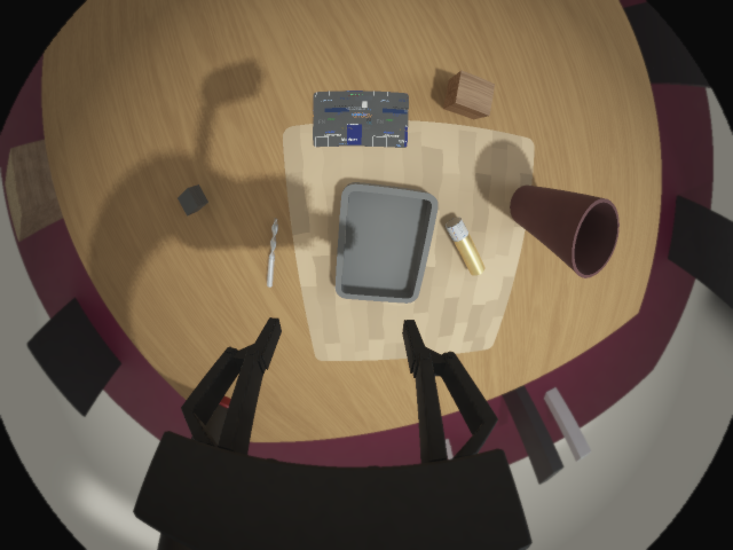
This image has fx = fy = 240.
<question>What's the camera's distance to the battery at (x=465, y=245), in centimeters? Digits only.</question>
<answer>22.7</answer>
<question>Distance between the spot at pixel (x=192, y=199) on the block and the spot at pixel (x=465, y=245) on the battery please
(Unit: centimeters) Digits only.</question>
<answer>27.9</answer>
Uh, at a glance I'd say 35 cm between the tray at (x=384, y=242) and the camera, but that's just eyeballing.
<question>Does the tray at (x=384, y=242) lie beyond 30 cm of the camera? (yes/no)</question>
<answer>No</answer>
